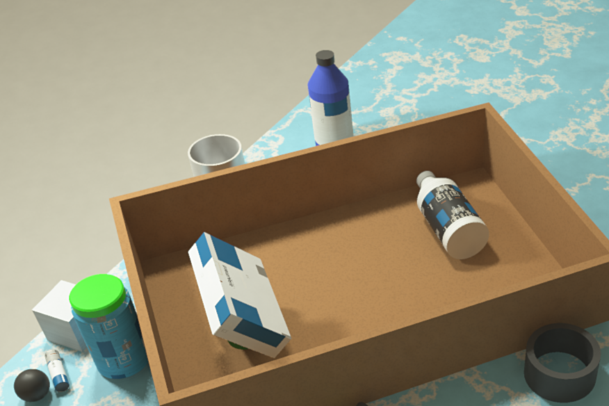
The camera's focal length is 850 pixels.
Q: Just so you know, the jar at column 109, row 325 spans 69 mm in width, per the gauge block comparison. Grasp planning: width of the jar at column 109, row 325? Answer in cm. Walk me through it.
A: Real size ≈ 6.9 cm (your figure)
So the width is 6.9 cm.
